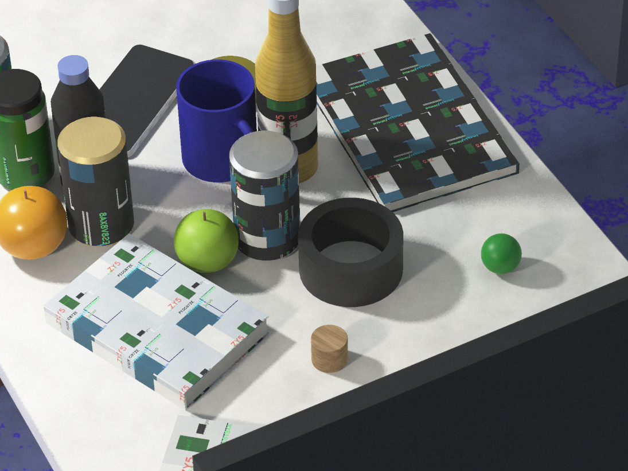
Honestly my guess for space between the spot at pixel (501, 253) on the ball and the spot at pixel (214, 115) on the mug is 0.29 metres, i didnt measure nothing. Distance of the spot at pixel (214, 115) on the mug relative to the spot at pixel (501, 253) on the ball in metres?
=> 0.32 metres.
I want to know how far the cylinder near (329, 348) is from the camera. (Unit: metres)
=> 2.27 metres.
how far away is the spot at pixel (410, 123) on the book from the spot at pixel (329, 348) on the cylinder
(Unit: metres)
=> 0.33 metres.
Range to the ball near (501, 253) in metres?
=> 2.34 metres.
